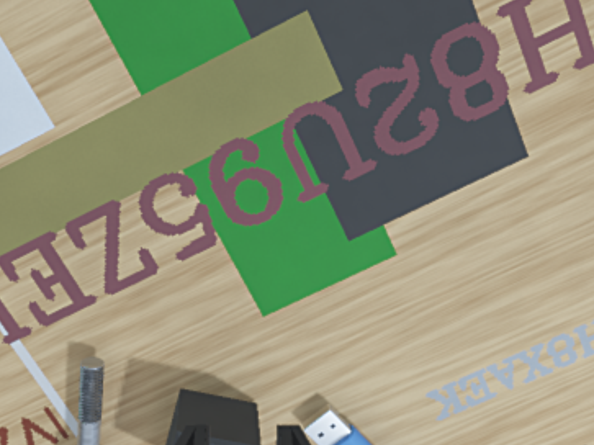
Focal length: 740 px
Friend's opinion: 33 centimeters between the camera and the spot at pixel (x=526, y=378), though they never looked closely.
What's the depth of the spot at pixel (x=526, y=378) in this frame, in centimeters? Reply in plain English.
Approximately 26.4 centimeters.
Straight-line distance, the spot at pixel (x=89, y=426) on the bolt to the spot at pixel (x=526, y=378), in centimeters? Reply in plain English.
Around 15.2 centimeters, point to point.
